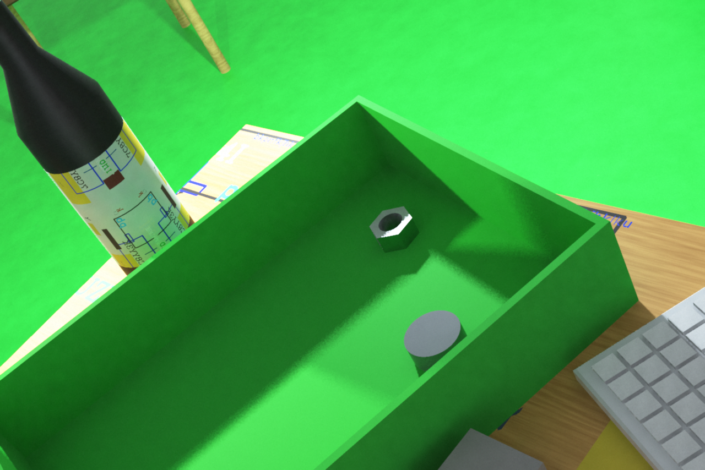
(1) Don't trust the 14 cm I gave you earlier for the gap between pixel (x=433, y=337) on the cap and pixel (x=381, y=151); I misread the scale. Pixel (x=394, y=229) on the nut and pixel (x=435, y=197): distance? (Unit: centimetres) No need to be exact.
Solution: 6 cm
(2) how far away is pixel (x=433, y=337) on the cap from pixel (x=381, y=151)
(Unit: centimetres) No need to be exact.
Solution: 24 cm
